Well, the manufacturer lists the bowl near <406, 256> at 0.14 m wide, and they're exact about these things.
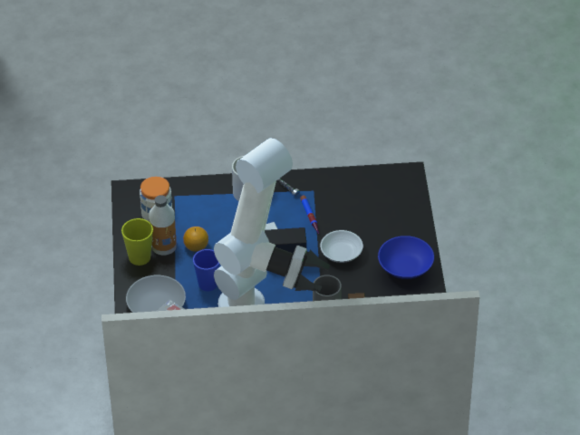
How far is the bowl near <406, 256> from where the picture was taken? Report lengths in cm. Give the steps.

True size = 14.0 cm, as given
Edges: (378, 257), (433, 257)
Apparent size = 433 − 378 = 55 px
Focal length ≈ 2100 px
Distance = focal length × true size ÷ apparent size = 2100 × 14.0 ÷ 55 = 534.5 cm
